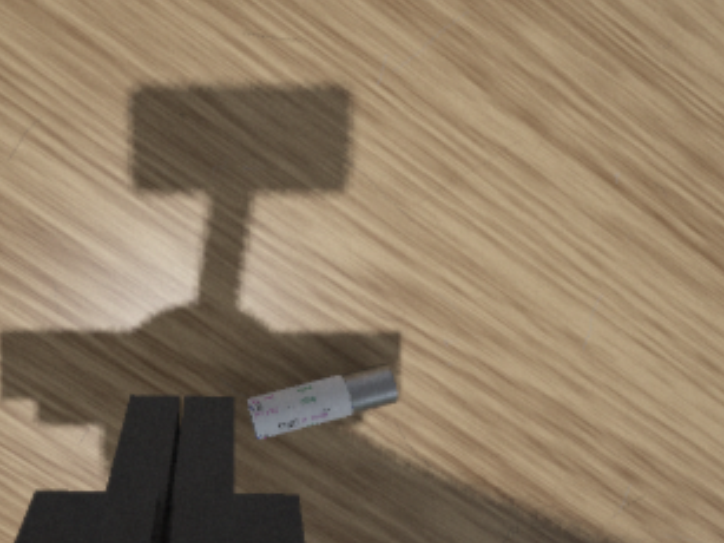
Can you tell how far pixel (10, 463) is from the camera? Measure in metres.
Roughly 0.179 metres.

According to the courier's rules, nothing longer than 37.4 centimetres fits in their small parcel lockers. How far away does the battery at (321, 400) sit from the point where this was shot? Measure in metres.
The battery at (321, 400) sits about 0.195 metres away.

